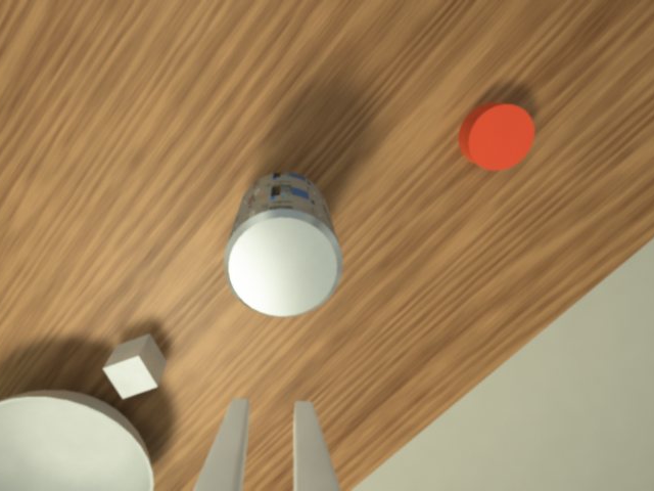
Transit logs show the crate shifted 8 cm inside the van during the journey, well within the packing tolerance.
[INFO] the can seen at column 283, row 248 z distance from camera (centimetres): 27
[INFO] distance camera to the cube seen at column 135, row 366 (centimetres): 38
